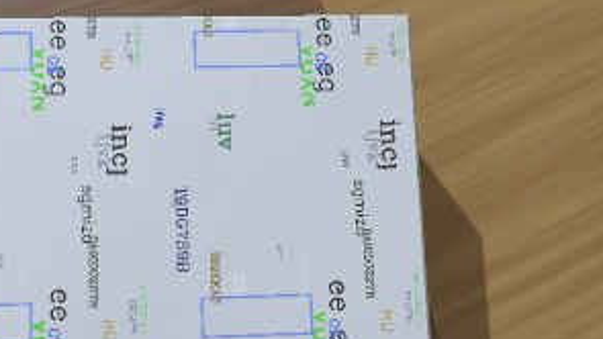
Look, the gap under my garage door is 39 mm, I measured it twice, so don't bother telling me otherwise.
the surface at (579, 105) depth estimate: 188 mm
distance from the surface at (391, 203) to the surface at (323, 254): 17 mm
